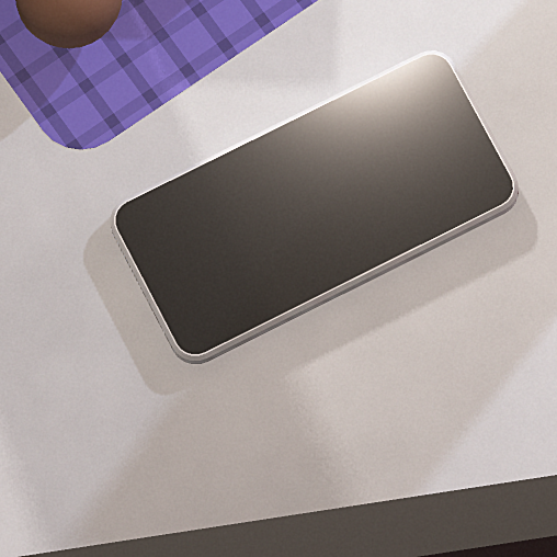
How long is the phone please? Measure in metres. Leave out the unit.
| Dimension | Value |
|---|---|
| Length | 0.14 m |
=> 0.14
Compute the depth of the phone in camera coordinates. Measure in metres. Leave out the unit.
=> 2.08
